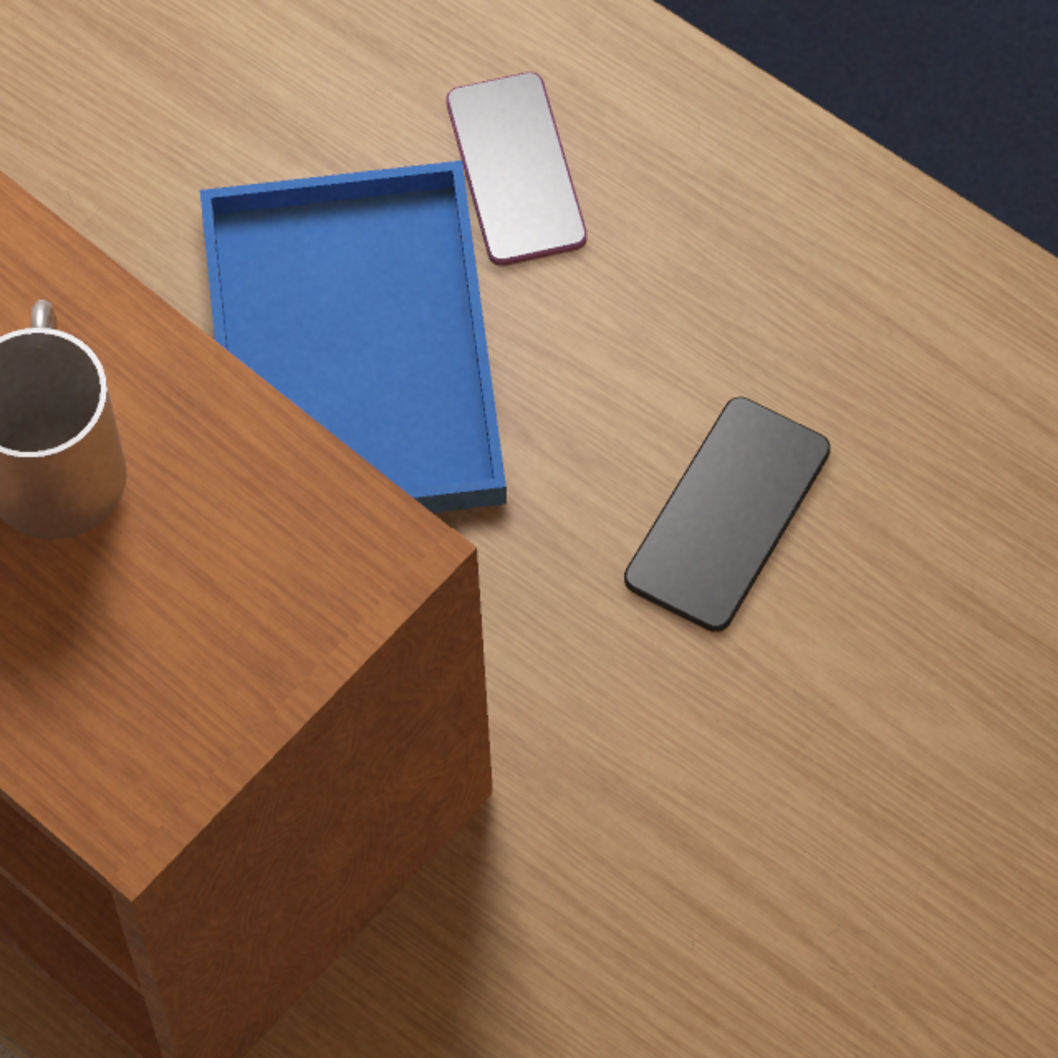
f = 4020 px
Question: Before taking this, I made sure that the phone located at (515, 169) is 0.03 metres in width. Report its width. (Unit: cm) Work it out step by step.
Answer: Actual span = 3.0 cm (your figure)
There's nothing to calculate: the width is 3.0 cm.
